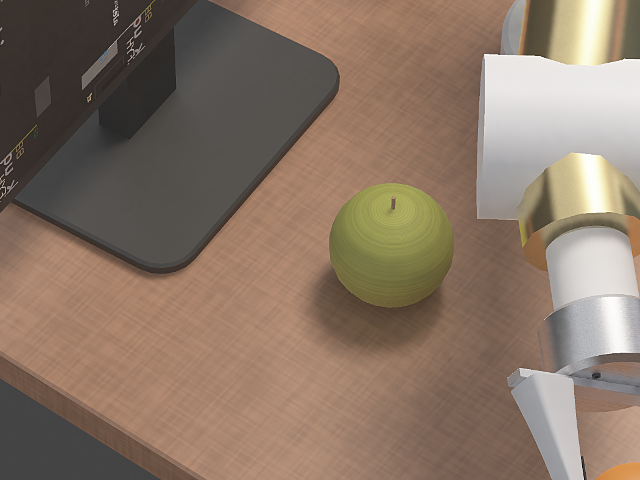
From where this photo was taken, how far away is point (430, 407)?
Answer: Point (430, 407) is at a depth of 6.1 feet.
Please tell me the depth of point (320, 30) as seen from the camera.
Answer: Point (320, 30) has a depth from the camera of 6.8 feet.
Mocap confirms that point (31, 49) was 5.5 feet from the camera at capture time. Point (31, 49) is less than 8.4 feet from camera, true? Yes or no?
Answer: Yes
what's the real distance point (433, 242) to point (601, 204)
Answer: Taking depth into account, point (433, 242) and point (601, 204) are 0.6 feet apart.
